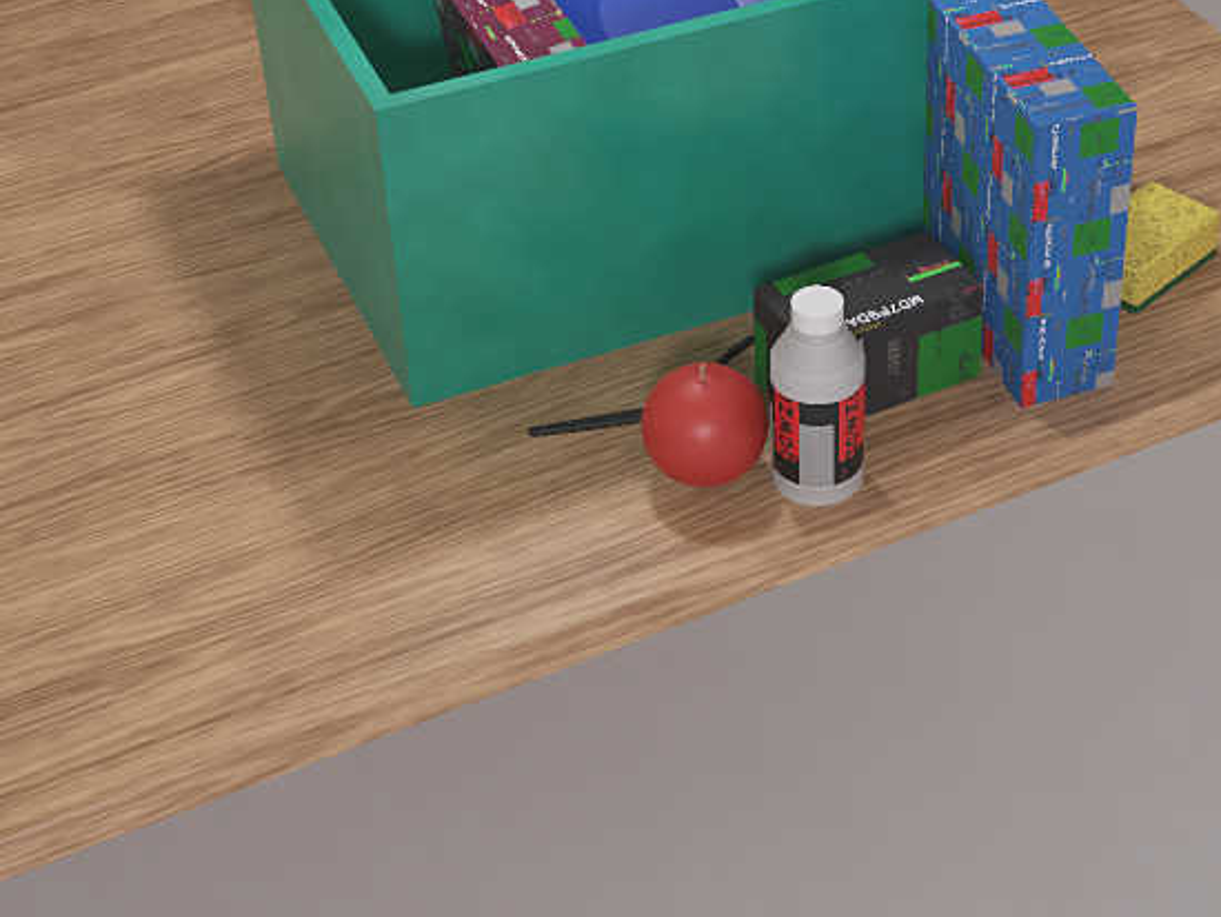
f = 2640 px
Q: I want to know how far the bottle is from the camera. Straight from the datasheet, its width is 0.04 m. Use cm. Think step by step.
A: Actual size ≈ 4.0 cm (your figure)
Edge pixels: (771, 396), (862, 396)
Size in the image = 862 − 771 = 91 px
Depth = focal length × actual size / size in the image = 2640 × 4.0 / 91 = 116.0 cm
